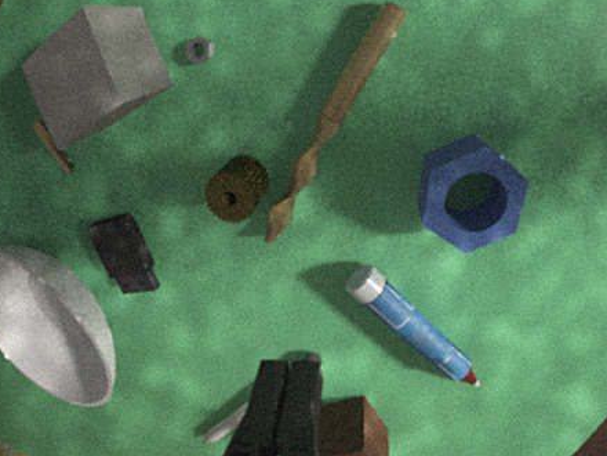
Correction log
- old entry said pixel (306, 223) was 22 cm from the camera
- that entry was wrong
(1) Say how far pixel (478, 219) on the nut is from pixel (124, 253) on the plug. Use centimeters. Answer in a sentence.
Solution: The distance is about 16.7 centimetres.
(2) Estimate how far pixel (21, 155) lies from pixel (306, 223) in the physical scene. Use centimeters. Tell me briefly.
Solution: About 16.9 centimetres apart.
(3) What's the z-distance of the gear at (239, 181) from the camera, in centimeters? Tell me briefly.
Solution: Roughly 14.2 centimetres.
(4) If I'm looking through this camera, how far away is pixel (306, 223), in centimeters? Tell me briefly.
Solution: Close to 17.1 centimetres.
